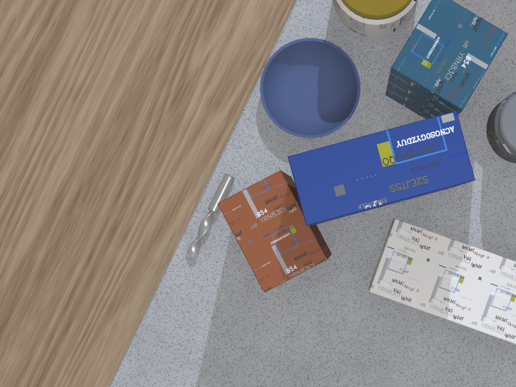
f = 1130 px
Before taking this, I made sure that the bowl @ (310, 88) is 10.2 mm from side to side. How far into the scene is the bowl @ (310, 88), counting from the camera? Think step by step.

10.2 mm can't be right, so I'll go by the picture.
Actual size ≈ 10.2 cm
Endpoints: (260, 88), (360, 88)
Size in pixels = 360 − 260 = 100 px
Depth = focal length × actual size / size in pixels = 1130 × 10.2 / 100 = 115.3 cm
